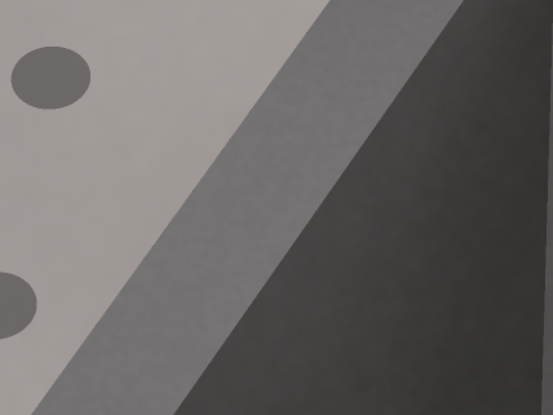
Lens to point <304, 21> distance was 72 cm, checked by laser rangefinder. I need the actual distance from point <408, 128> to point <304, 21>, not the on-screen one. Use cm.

Approximately 26 cm.

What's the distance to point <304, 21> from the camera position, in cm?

72 cm.

